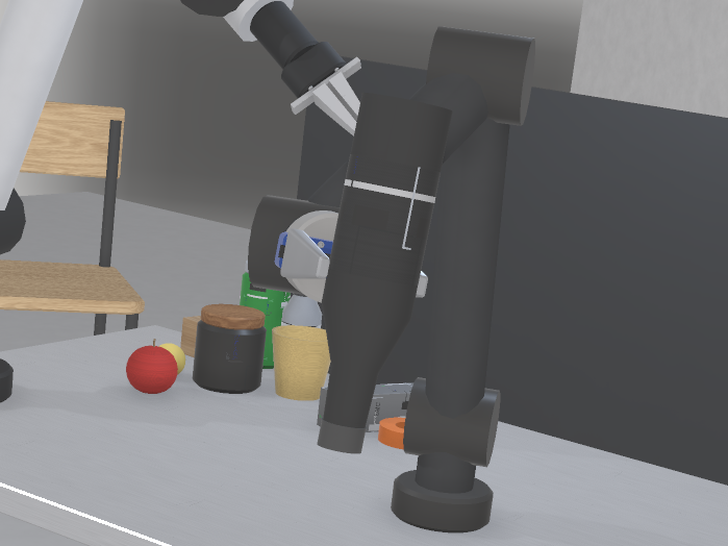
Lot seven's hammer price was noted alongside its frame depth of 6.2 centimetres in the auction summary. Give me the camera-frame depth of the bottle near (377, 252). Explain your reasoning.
Physical size ≈ 23.1 cm
Opposite edges: (338, 451), (407, 99)
Size in pixels = √((407 - 338)² + (451 - 99)²) = 359 px
Focal length ≈ 1650 px
Depth = focal length · physical size / size in pixels = 1650 · 23.1 / 359 = 106.2 cm
